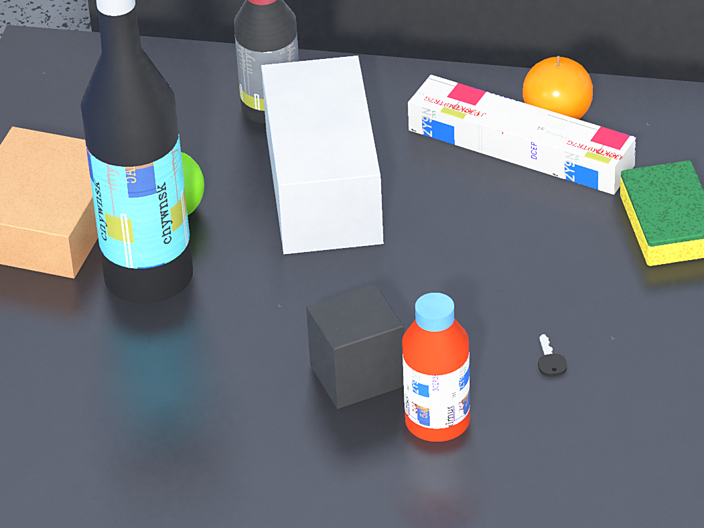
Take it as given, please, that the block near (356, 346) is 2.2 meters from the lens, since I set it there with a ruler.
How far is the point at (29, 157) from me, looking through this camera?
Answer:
The depth is 2.42 meters.
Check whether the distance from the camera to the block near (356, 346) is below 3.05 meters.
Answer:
Yep.
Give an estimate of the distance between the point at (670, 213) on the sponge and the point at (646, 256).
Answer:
I get 0.04 meters.
